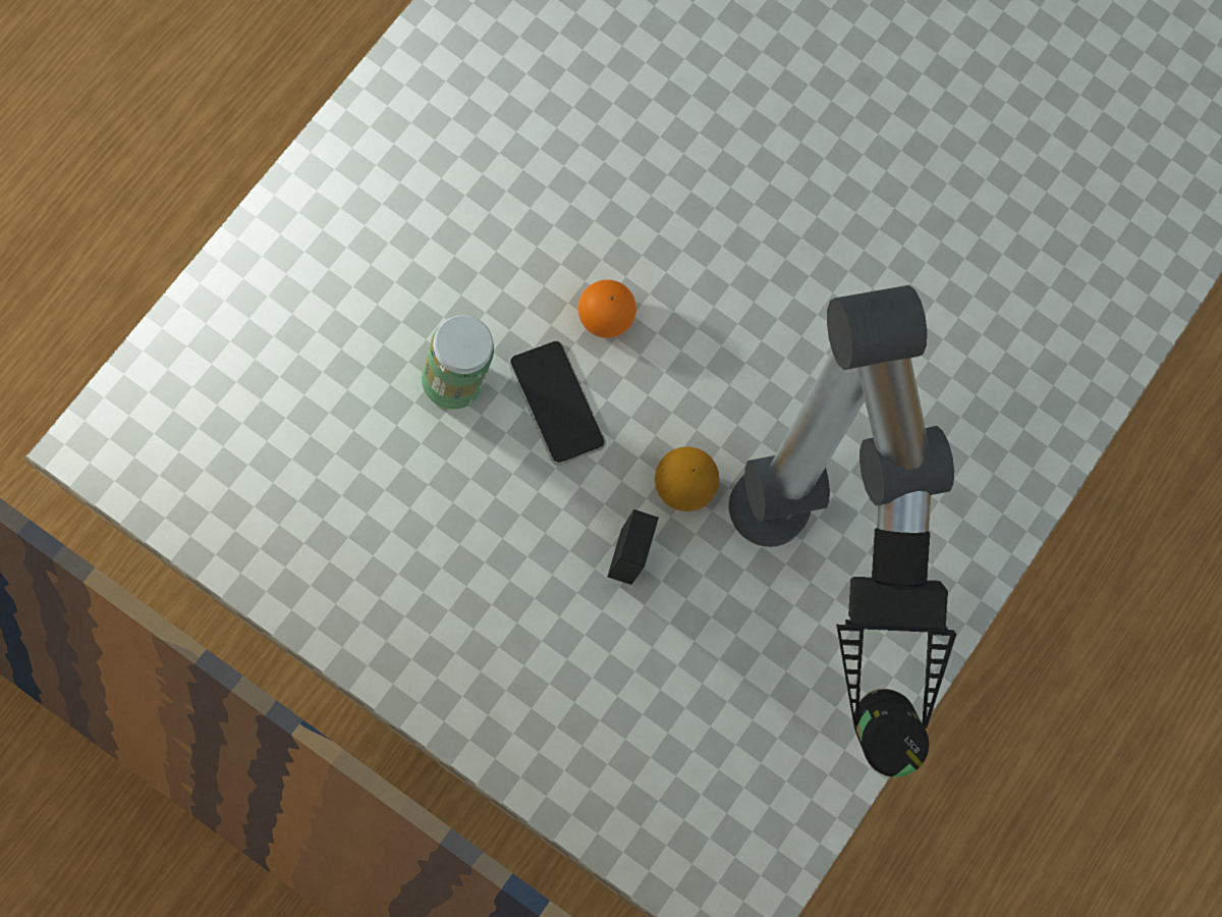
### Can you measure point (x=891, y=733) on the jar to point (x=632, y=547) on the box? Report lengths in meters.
0.42 m.

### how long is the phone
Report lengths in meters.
0.15 m.

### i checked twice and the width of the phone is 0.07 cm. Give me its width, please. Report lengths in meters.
Roughly 0.07 m. The 0.07 cm figure must have the wrong number or unit.

